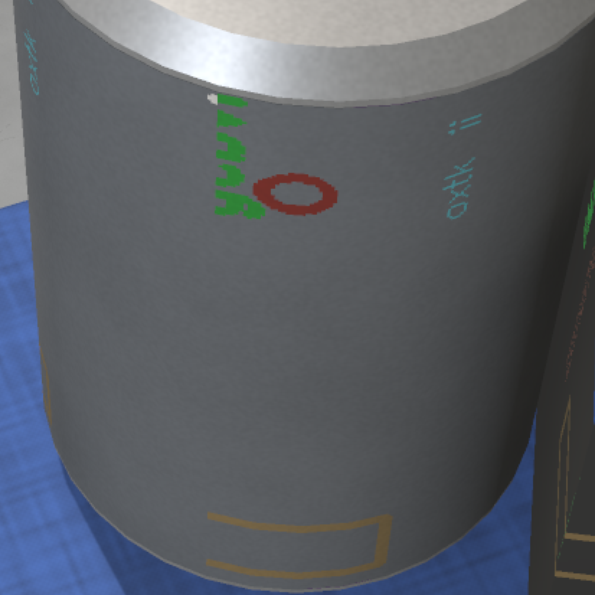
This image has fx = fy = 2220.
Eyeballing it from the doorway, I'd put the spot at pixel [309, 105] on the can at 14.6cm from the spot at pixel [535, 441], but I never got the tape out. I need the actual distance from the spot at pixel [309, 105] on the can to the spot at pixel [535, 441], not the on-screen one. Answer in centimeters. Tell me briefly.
They're about 11.4cm apart.
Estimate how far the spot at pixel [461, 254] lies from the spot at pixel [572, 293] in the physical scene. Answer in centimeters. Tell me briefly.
It comes to 4.4cm.
